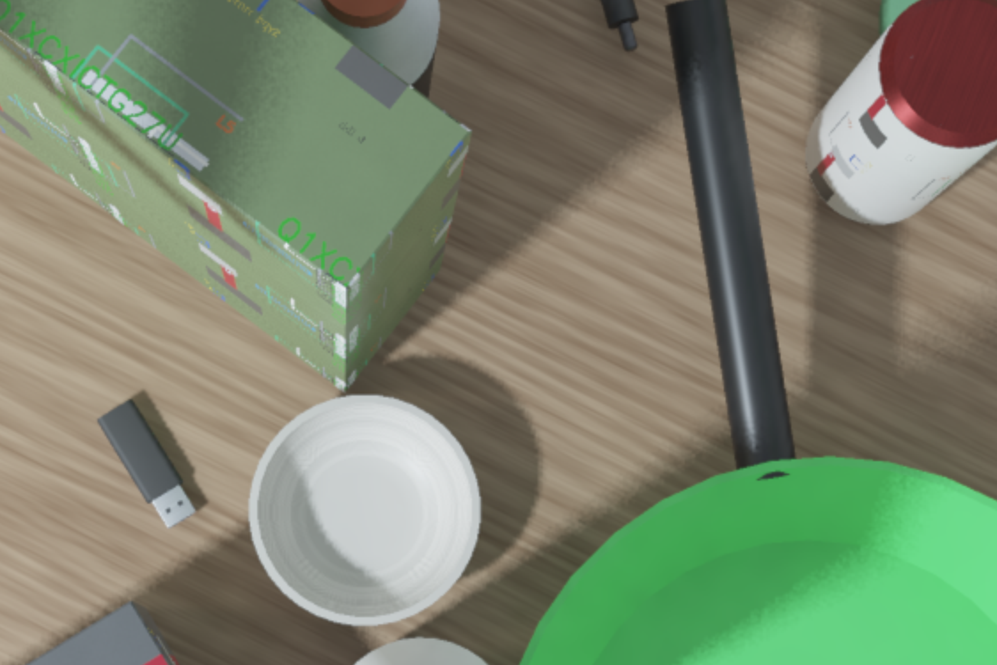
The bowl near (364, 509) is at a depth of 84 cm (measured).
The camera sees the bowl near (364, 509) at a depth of 84 cm.
